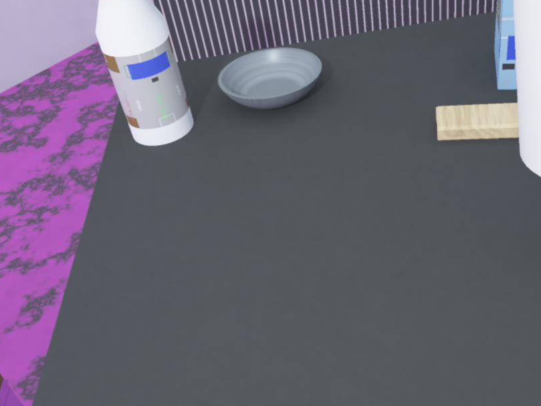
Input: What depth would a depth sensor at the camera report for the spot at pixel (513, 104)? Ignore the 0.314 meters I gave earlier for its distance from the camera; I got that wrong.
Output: The camera sees the spot at pixel (513, 104) at a depth of 0.432 meters.
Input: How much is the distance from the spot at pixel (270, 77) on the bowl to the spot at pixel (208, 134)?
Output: A string stretched from the spot at pixel (270, 77) on the bowl to the spot at pixel (208, 134) would measure 0.084 meters.
